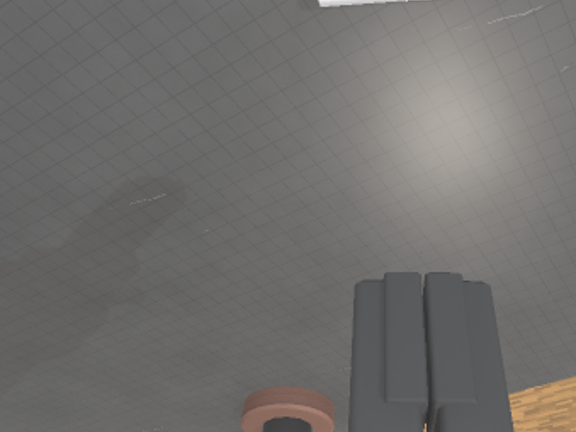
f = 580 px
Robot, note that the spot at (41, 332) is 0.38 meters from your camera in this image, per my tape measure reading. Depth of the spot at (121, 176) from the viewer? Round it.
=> The spot at (121, 176) is at a depth of 0.28 meters.
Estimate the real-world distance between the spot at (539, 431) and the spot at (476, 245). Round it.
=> As the crow flies, the spot at (539, 431) to the spot at (476, 245) is 1.86 meters.
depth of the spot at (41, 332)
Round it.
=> Along the camera's viewing axis, the spot at (41, 332) is 0.38 meters out.
